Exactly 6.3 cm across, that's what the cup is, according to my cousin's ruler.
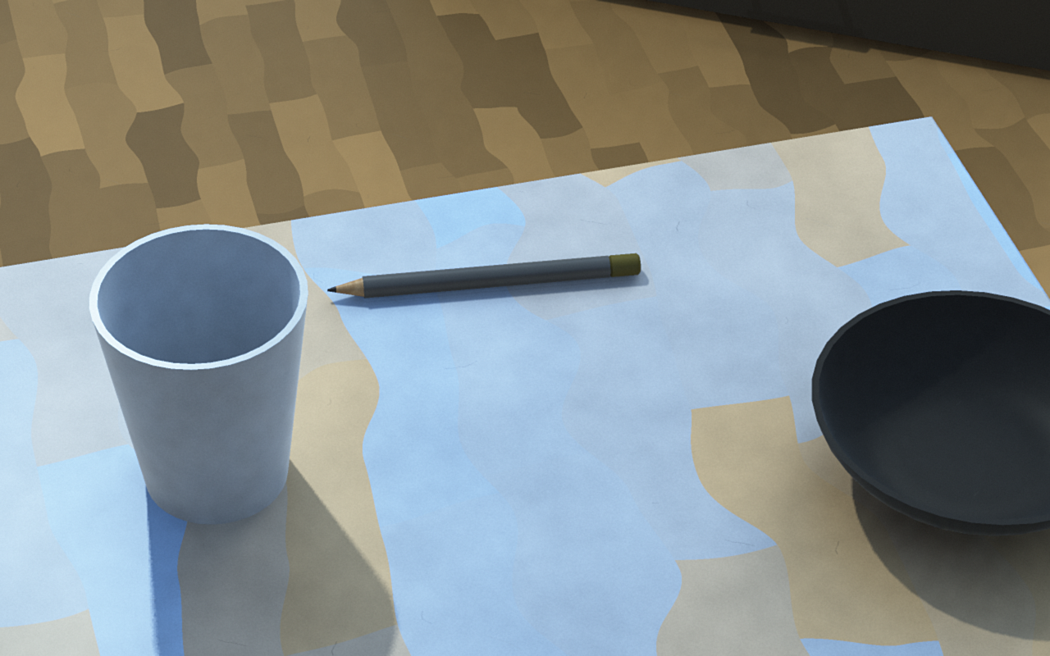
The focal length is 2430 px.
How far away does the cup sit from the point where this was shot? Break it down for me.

Physical size = 6.3 cm (from the question)
Endpoints: (119, 401), (302, 342)
Size in pixels = sqrt((302 - 119)^2 + (401 - 342)^2) = 192 px
Distance from the camera = focal length * physical size / size in pixels = 2430 * 6.3 / 192 = 79.7 cm
